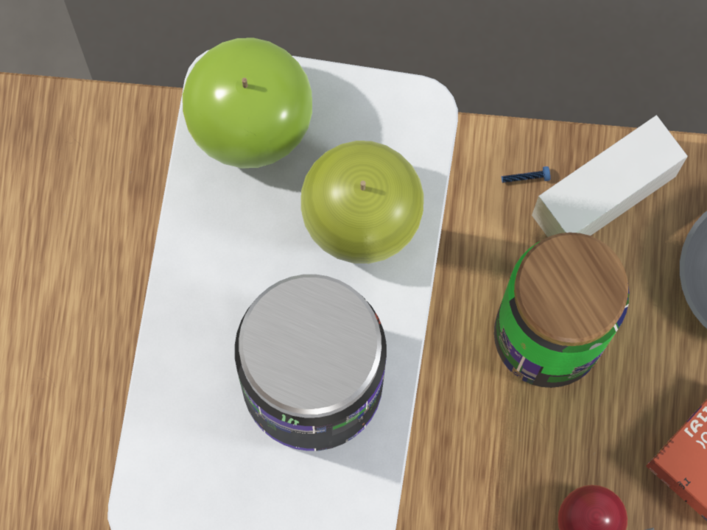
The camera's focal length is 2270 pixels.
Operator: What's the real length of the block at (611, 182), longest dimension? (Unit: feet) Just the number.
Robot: 0.3
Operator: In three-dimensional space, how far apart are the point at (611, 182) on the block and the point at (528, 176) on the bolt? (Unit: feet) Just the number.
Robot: 0.2
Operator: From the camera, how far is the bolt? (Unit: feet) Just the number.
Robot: 4.8
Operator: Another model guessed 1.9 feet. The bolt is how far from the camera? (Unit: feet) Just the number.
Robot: 4.8
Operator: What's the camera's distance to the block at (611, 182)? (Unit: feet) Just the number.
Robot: 4.6
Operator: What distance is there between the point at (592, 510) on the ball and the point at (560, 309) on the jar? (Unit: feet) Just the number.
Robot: 0.5
